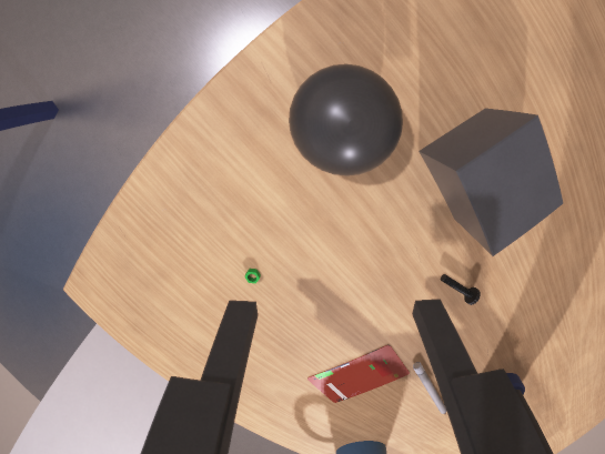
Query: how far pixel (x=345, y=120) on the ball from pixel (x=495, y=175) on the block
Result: 7.7 cm
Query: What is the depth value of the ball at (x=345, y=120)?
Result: 11.5 cm
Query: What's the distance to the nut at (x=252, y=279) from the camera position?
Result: 21.3 cm
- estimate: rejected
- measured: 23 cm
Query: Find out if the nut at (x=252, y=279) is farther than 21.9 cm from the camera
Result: yes
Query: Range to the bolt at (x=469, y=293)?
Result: 22 cm
